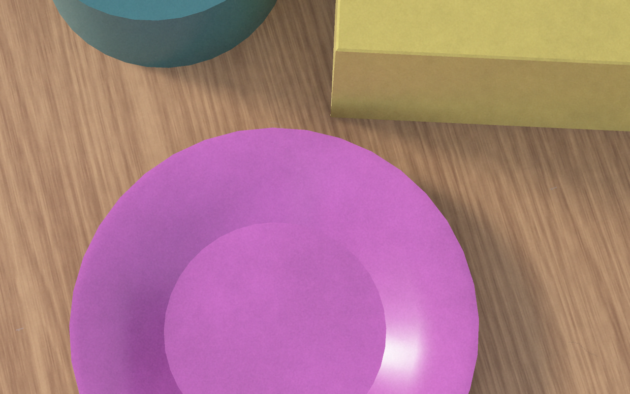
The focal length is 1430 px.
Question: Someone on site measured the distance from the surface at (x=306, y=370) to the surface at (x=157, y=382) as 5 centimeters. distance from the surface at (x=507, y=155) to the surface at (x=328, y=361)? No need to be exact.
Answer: About 10 centimeters

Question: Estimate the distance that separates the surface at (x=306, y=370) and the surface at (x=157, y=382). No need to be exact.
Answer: 5 centimeters

